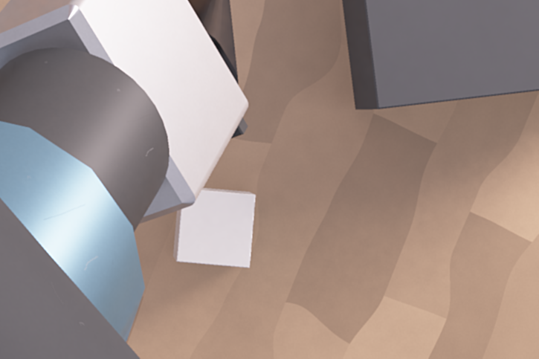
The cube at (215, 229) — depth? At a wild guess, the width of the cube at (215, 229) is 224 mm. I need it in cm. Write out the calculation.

Real size ≈ 3.8 cm
Endpoints: (176, 223), (252, 230)
Size in the image = √((252 - 176)² + (230 - 223)²) = 76 px
Focal length ≈ 1910 px
Depth = focal length × real size / size in the image = 1910 × 3.8 / 76 = 95.5 cm
